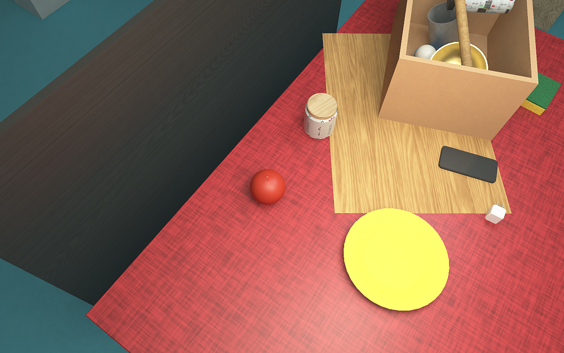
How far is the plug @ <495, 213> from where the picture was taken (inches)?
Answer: Roughly 36.9in from the viewpoint.
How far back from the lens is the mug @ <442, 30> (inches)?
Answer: Somewhere near 43.9in.
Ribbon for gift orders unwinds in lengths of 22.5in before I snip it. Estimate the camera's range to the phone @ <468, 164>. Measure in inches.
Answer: Maybe 40.7in.
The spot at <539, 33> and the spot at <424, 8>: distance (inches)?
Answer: Straight line: 14.9in.
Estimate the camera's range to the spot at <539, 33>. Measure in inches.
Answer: I'd estimate 50in.
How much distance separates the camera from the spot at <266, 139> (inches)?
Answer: Roughly 42.3in from the viewpoint.
